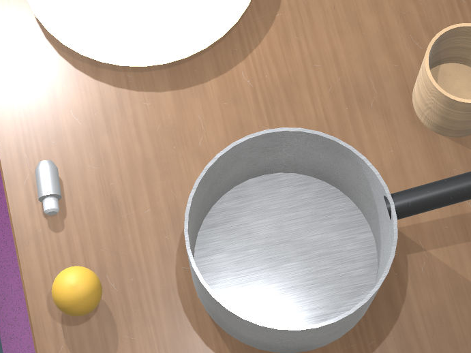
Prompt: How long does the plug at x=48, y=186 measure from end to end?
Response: It's about 2 inches long.

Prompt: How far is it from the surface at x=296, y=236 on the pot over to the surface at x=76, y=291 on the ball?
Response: Approximately 7.8 inches.

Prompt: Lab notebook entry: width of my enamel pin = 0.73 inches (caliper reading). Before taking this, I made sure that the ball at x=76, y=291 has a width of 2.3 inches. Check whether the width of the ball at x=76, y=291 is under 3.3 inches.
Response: yes

